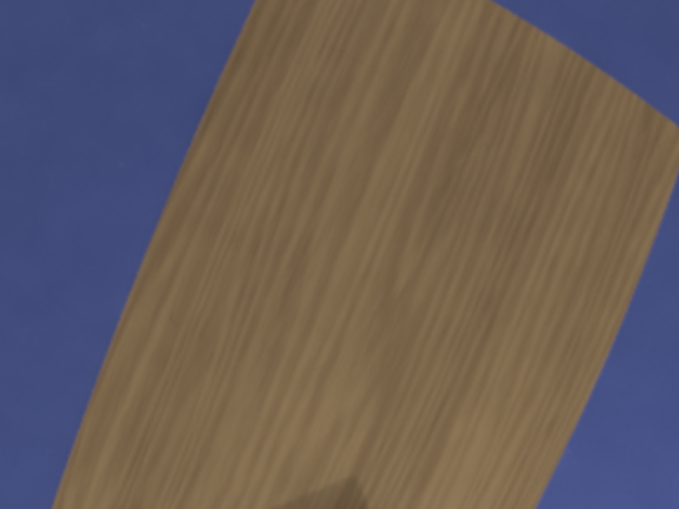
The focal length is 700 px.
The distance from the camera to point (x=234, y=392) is 0.351 meters.
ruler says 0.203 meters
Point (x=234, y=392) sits 0.203 meters from the camera.
